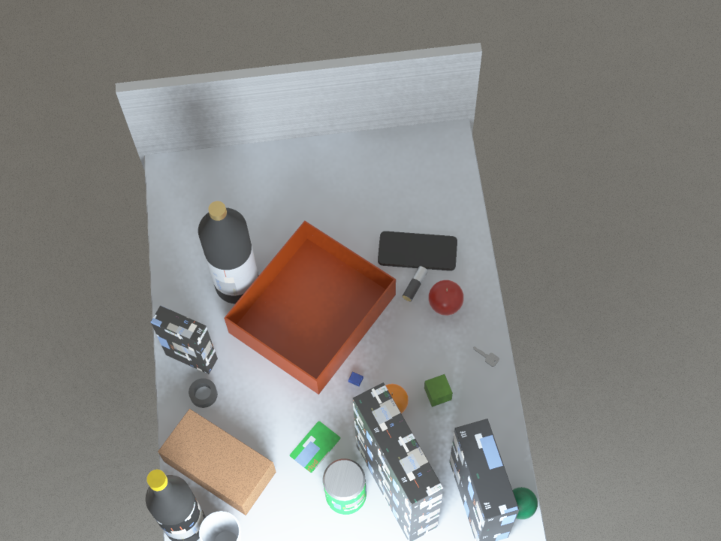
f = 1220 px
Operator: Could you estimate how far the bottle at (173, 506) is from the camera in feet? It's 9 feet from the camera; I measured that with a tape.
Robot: 9 feet
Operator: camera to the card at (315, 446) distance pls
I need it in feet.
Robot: 10.2 feet
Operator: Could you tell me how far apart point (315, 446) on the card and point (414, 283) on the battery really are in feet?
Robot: 1.7 feet
